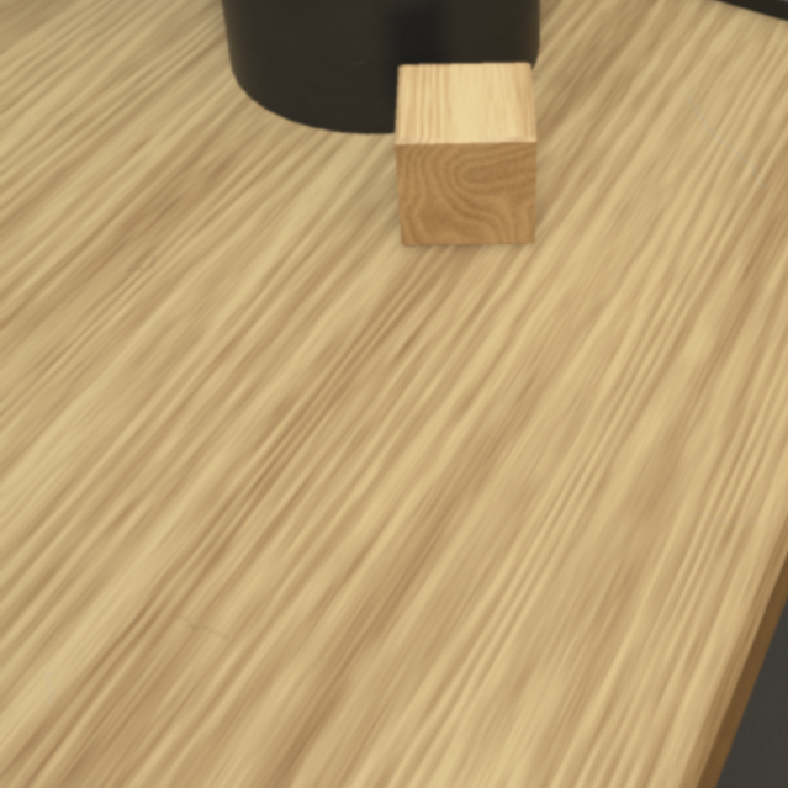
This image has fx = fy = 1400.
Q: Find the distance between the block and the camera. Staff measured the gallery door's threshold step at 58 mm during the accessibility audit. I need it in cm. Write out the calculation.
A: Physical span ≈ 2.7 cm
Edges: (396, 155), (535, 153)
Apparent span = √((535 - 396)² + (155 - 153)²) = 139 px
Depth = focal length · physical span / apparent span = 1400 · 2.7 / 139 = 27.2 cm
